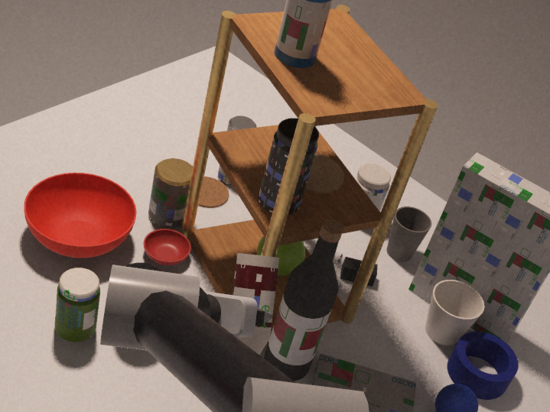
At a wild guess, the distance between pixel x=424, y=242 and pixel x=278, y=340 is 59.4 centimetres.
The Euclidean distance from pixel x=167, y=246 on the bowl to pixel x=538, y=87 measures 254.9 centimetres.
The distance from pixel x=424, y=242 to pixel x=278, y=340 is 48.6 centimetres.
